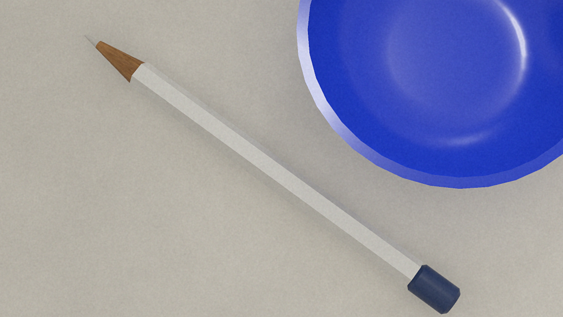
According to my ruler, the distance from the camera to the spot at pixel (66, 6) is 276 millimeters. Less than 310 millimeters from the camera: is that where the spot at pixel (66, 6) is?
yes
